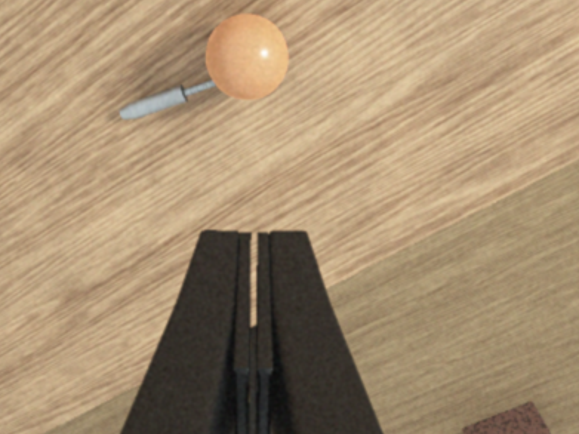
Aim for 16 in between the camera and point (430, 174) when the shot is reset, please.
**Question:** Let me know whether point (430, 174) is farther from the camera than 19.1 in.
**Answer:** no

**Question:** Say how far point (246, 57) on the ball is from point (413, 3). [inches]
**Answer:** about 3.7 in

